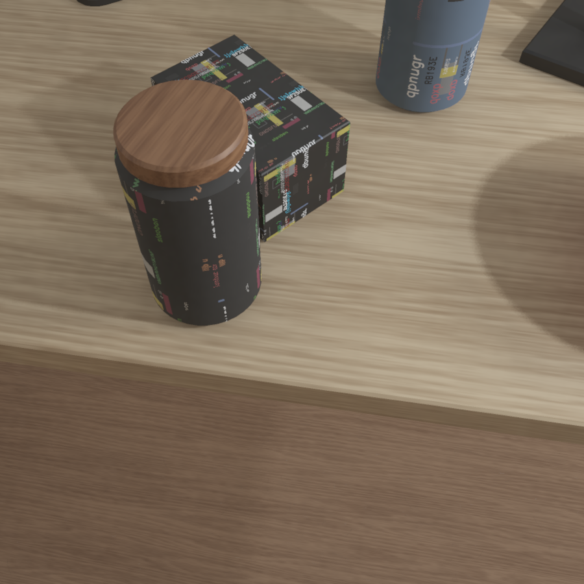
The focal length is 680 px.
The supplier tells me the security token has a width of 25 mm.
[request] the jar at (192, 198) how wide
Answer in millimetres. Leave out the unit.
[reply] 74
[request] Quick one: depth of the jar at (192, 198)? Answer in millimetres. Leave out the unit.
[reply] 357
